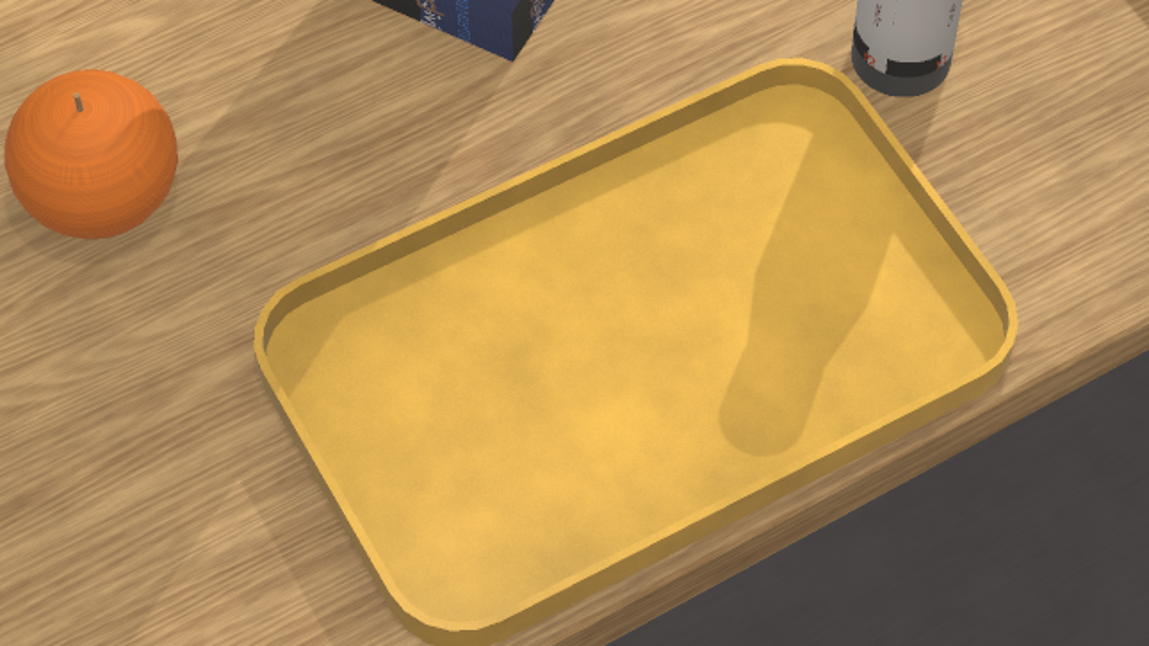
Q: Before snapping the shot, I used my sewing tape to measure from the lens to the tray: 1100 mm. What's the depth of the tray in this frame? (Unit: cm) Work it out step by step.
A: Distance = 110.0 cm (given)
No estimate is needed, so the answer is 110.0 cm.
